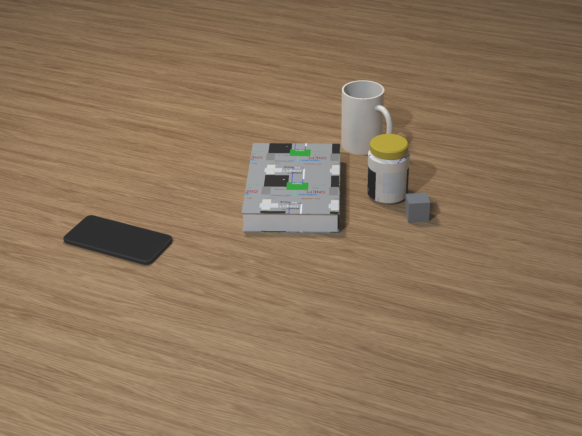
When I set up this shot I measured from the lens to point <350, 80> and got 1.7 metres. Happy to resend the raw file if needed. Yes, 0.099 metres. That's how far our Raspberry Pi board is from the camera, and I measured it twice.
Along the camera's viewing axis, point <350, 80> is 1.7 metres out.
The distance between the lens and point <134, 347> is 1.2 metres.
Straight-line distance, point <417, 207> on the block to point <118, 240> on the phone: 0.4 metres.
